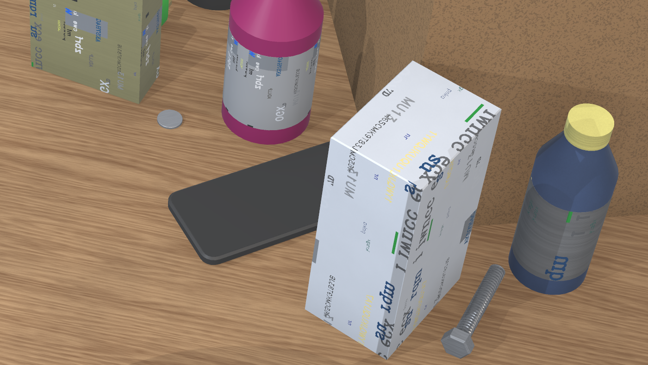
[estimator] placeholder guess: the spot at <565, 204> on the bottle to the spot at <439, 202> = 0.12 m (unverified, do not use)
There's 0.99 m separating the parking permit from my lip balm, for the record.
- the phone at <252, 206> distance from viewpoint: 1.21 m
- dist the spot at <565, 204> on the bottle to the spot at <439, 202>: 0.11 m
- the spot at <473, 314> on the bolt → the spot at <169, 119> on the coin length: 0.28 m
